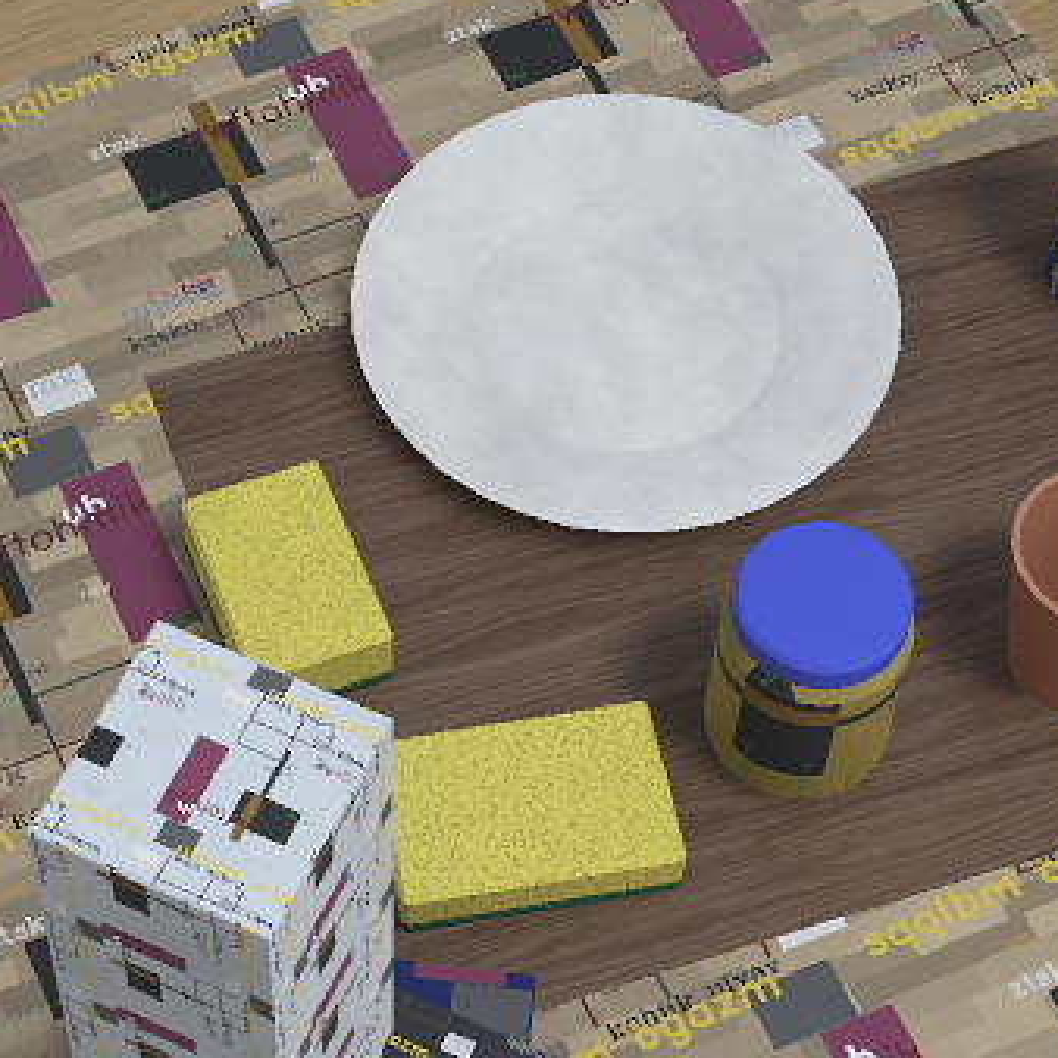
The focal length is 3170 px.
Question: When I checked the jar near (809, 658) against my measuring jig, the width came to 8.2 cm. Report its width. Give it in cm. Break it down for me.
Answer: True size ≈ 8.2 cm (given)
So the width is 8.2 cm.
